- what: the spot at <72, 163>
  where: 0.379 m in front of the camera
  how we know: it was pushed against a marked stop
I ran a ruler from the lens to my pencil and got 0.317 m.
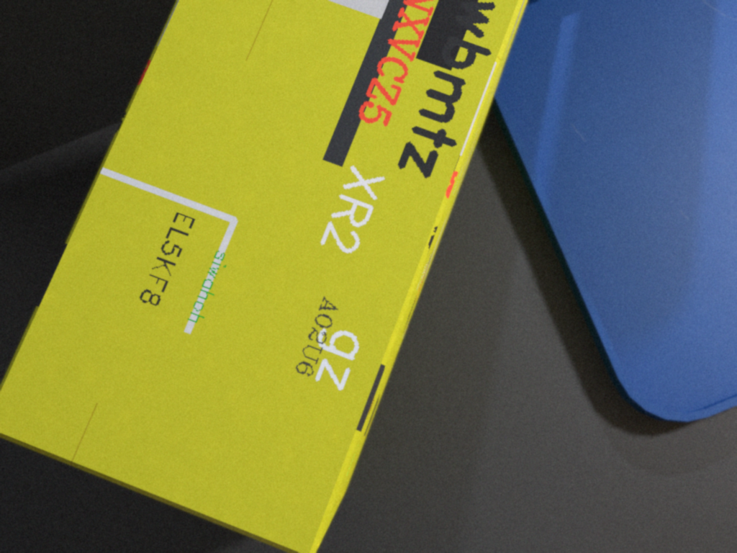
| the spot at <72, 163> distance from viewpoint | 0.379 m |
